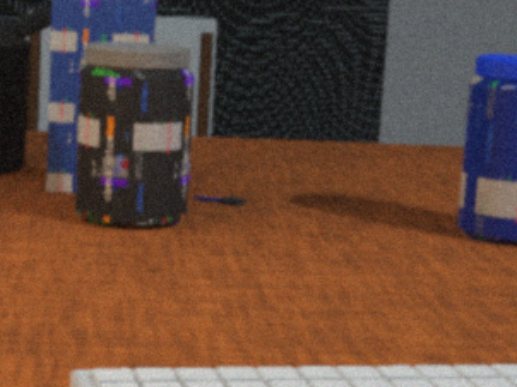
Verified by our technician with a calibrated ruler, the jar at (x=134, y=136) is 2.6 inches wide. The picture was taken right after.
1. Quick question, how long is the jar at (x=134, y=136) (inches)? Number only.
4.2
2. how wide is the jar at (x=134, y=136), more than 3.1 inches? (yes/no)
no
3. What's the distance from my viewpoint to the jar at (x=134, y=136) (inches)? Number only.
29.5
